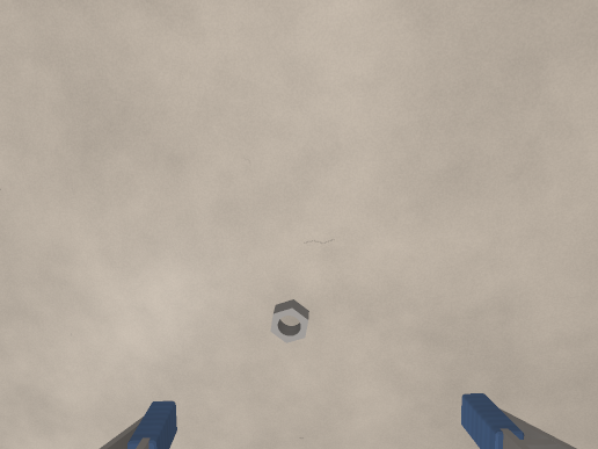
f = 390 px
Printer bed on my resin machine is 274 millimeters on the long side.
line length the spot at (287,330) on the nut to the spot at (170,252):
65 millimeters
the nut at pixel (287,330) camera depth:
181 millimeters
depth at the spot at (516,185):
159 millimeters
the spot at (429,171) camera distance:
159 millimeters
